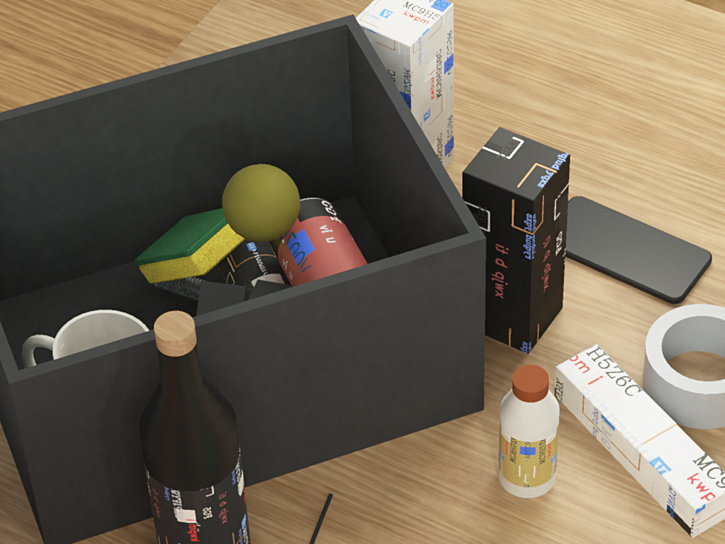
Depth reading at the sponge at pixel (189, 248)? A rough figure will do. 2 metres.
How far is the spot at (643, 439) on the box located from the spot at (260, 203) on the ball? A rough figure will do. 0.4 metres.
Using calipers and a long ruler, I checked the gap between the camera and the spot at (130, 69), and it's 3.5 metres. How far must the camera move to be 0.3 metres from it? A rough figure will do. 3.2 metres.
